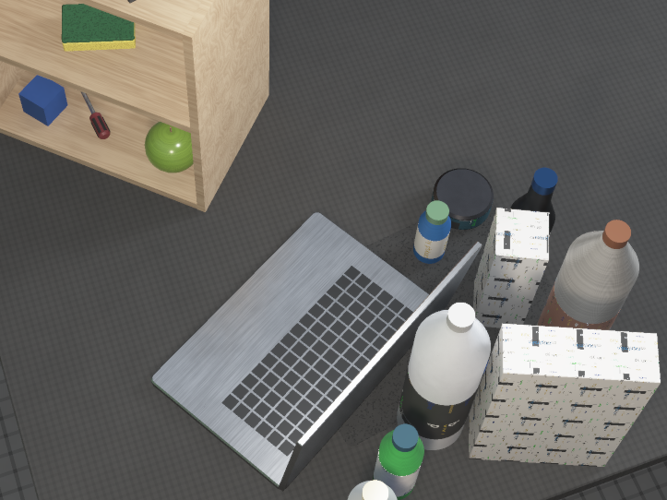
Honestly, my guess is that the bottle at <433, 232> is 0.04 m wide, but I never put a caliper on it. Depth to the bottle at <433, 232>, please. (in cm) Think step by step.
Physical span ≈ 4.3 cm
Edge pixels: (417, 228), (448, 235)
Span in pixels = √((448 − 417)² + (235 − 228)²) = 32 px
Focal length ≈ 1320 px
Distance = focal length × physical span / span in pixels = 1320 × 4.3 / 32 = 177.4 cm
